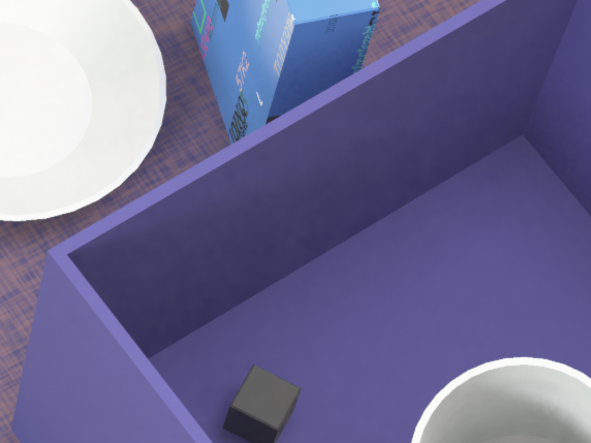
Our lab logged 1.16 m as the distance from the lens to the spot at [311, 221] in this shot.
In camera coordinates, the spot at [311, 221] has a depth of 1.16 m.
